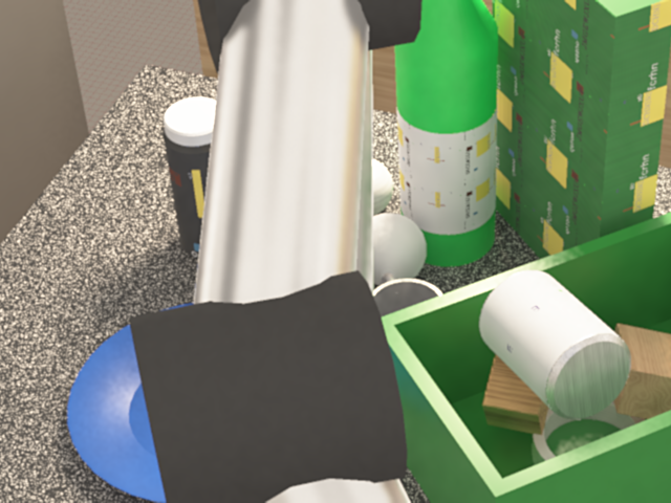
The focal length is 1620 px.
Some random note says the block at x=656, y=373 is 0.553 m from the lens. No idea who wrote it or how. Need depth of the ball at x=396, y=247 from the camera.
Its depth is about 1.429 m.
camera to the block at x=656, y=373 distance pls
1.273 m from the camera.
